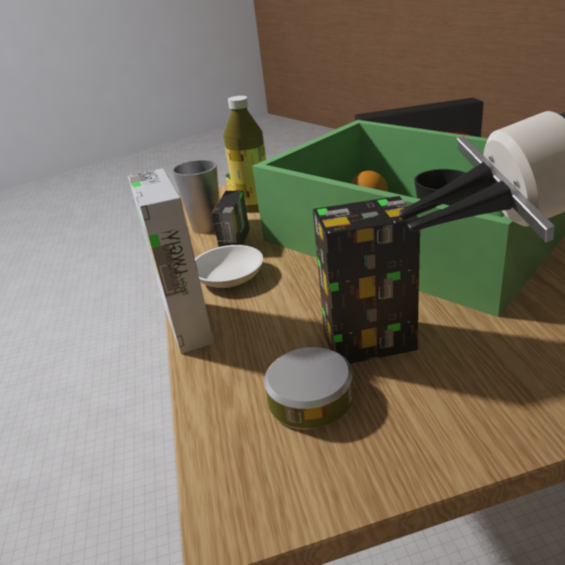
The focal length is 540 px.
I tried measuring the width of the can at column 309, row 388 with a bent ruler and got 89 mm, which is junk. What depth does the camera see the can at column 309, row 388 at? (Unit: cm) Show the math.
Physical size ≈ 8.2 cm
Opposite edges: (265, 392), (353, 384)
Apparent size = √((353 - 265)² + (392 - 384)²) = 88 px
Distance = focal length × physical size / apparent size = 540 × 8.2 / 88 = 50.3 cm
